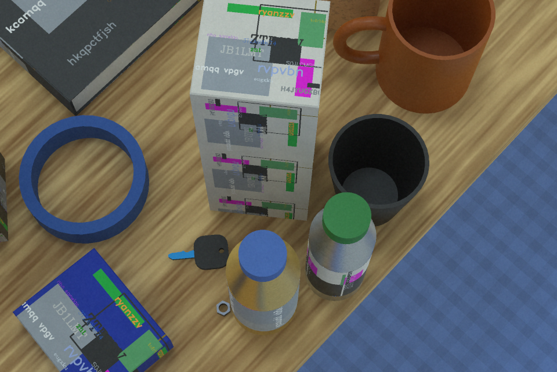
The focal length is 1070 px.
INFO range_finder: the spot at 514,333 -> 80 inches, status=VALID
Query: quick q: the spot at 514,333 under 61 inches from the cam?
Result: Nope.
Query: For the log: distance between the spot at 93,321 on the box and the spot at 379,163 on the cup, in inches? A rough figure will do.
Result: It comes to 13 inches.
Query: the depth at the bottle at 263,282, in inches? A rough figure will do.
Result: It's 36 inches away.
